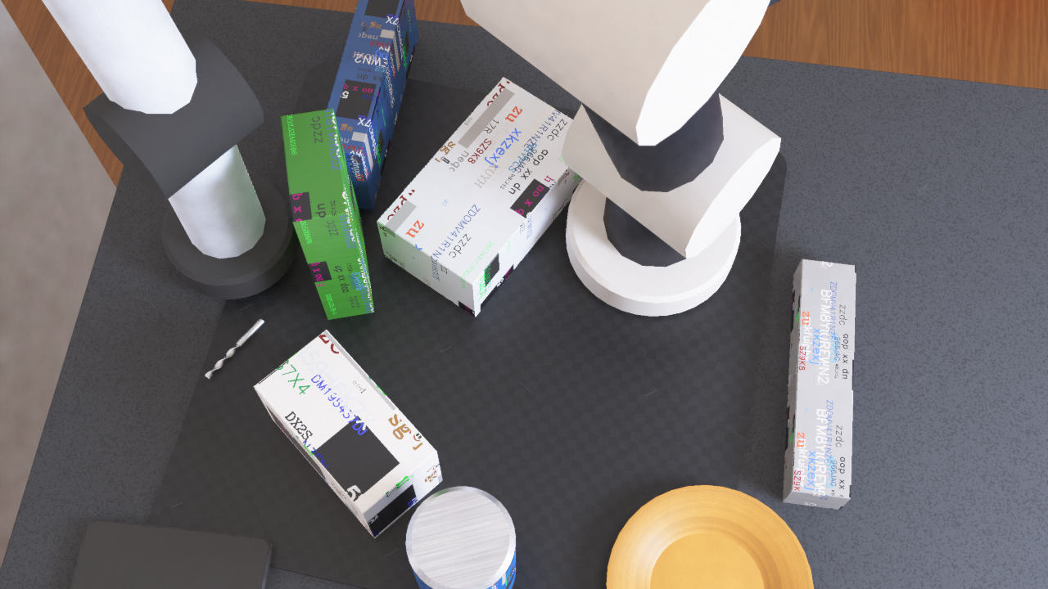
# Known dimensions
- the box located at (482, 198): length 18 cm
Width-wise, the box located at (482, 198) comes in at 10.9 cm.
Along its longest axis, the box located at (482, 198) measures 18 cm.
